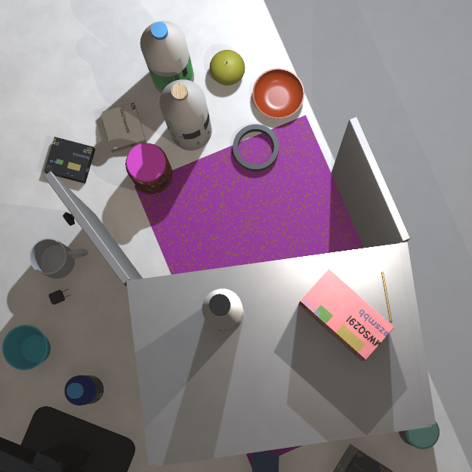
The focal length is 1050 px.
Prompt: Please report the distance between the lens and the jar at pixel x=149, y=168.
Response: 6.8 ft

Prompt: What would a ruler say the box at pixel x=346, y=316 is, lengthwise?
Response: 0.4 ft

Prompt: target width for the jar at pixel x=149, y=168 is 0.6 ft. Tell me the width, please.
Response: 0.3 ft

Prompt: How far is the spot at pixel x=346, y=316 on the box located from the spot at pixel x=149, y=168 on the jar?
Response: 2.1 ft

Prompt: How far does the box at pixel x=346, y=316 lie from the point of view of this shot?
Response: 5.3 ft

